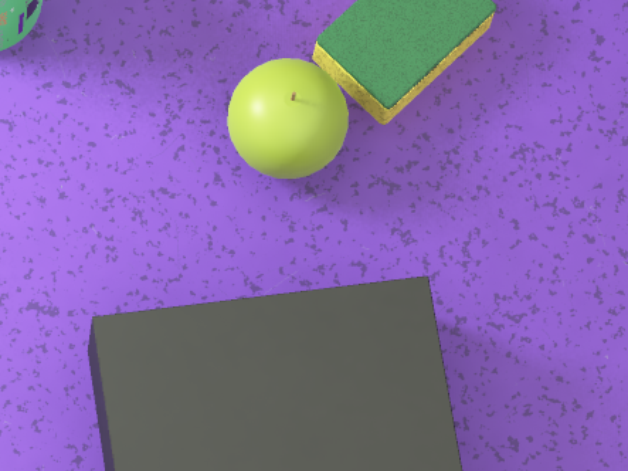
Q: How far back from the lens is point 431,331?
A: around 8.8 feet
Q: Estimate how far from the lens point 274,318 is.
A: around 8.8 feet
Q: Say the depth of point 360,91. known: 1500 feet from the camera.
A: It looks closer to 9.1 feet, so I'd double-check that 1500 feet.
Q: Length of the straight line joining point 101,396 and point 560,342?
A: around 1 foot
